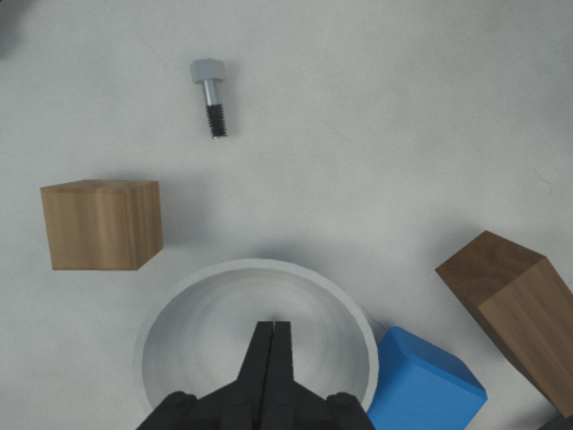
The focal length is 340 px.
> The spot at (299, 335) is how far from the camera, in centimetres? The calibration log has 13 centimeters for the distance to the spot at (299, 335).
13 centimeters
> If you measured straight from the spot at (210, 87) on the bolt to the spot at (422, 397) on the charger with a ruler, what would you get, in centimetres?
~12.5 centimeters
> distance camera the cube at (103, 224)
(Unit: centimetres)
~10 centimeters
